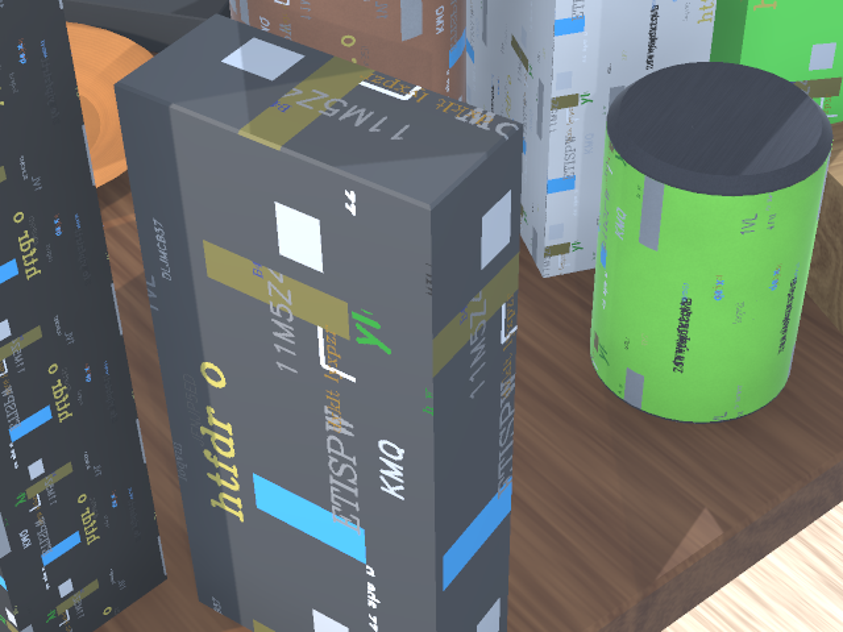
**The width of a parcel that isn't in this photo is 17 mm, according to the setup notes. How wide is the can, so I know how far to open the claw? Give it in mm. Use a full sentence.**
For the can, the width is 72 mm.

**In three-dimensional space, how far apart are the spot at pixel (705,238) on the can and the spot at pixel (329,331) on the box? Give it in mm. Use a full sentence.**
Measured point to point, the spot at pixel (705,238) on the can and the spot at pixel (329,331) on the box are 169 mm apart.

